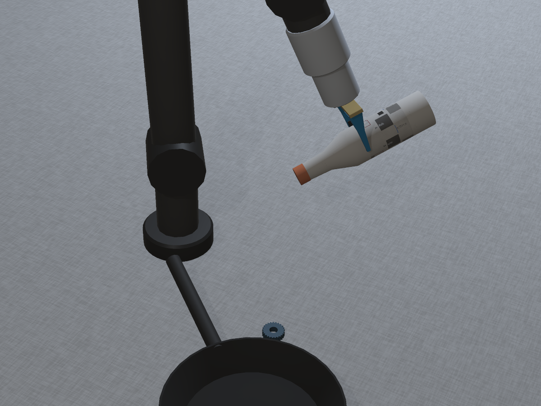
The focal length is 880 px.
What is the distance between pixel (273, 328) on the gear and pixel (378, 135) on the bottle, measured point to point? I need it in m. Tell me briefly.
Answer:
Looks like 0.337 m.
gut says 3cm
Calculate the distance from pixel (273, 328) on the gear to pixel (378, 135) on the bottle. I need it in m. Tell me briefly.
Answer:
Somewhere around 0.337 m.
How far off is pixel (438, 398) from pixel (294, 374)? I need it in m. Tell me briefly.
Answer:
Around 0.198 m, point to point.
